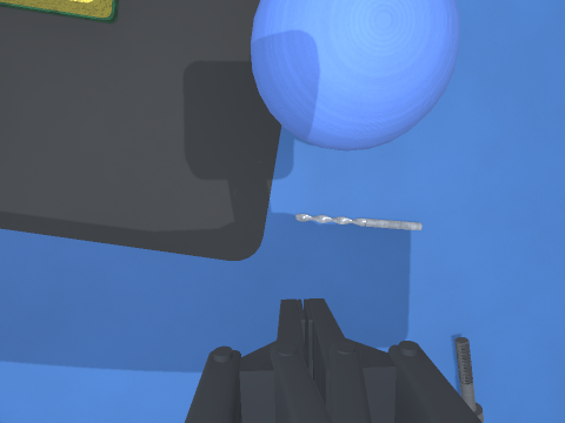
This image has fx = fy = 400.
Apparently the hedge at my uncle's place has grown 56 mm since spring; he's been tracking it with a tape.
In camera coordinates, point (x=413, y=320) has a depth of 190 mm.
